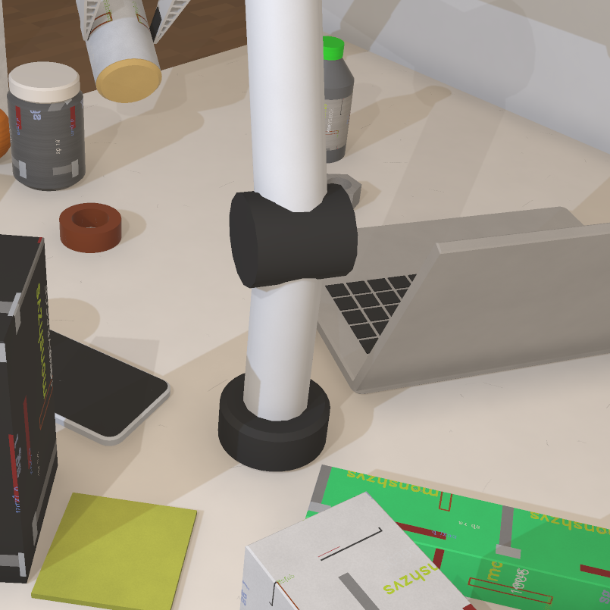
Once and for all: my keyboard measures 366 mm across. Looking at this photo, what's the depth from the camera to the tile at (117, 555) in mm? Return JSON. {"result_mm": 623}
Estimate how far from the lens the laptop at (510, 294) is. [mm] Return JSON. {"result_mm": 683}
